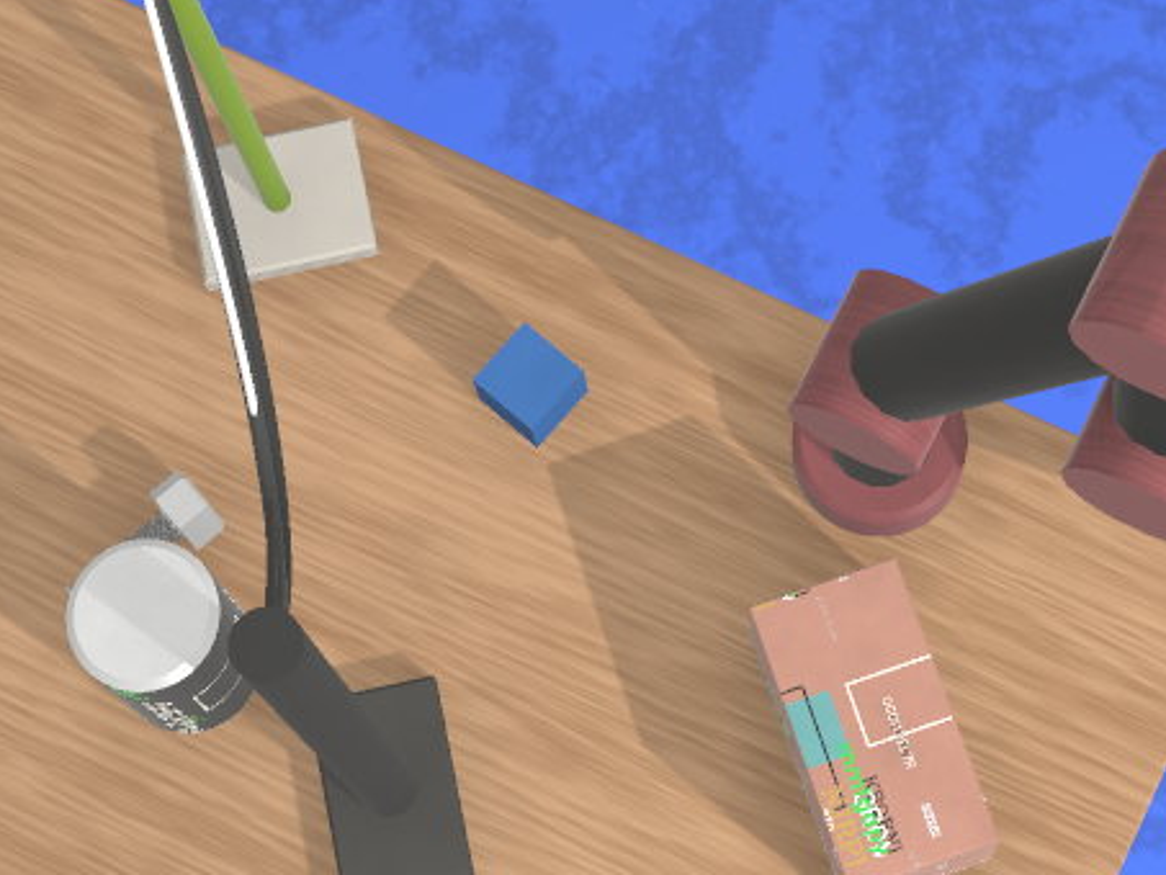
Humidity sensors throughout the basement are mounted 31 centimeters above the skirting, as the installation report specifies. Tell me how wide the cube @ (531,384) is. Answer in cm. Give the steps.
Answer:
Depth ≈ 151.4 cm
Edge pixels: (498, 354), (565, 415)
Size in pixels = √((565 - 498)² + (415 - 354)²) = 91 px
Focal length ≈ 3310 px
Actual size = depth · size in pixels / focal length = 151.4 · 91 / 3310 = 4.2 cm
